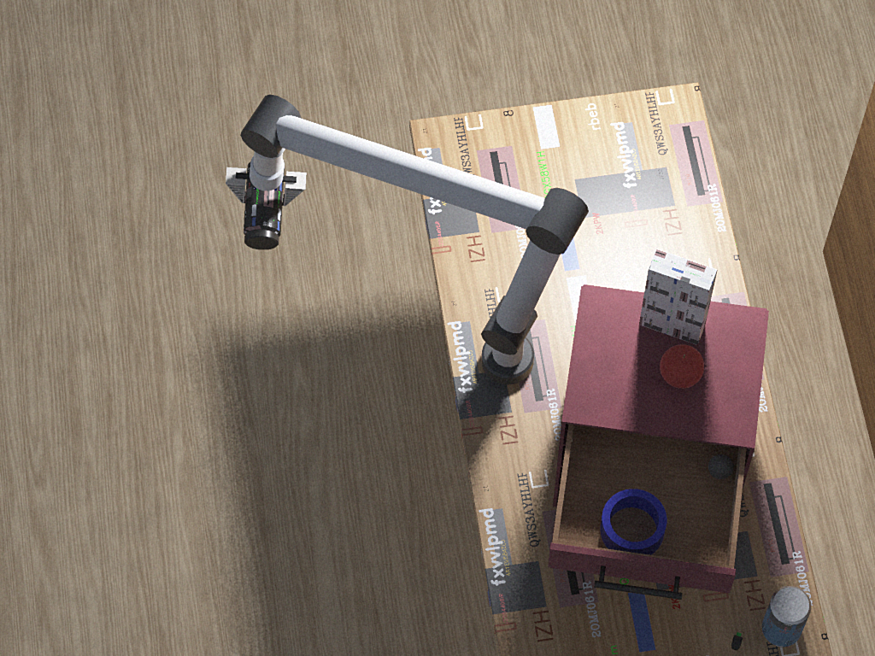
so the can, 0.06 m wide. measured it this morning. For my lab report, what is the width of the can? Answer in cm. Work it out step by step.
Physical size = 6.0 cm (from the question)
Answer: 6.0 cm
